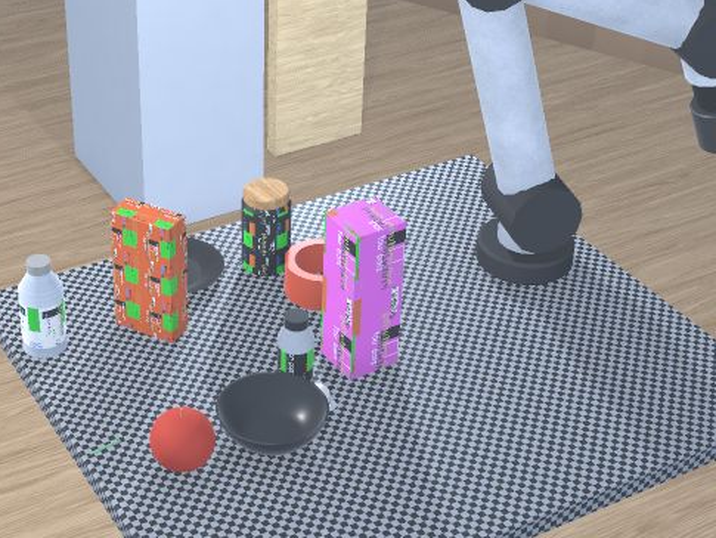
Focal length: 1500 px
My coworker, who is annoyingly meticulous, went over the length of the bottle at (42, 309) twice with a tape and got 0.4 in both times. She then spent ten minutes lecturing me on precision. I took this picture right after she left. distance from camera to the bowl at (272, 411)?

5.9 ft

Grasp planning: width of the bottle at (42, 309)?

0.2 ft

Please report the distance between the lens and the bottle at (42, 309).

6.1 ft

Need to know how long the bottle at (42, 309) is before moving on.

About 0.4 ft, going by the photo. Is 0.4 in a typo?

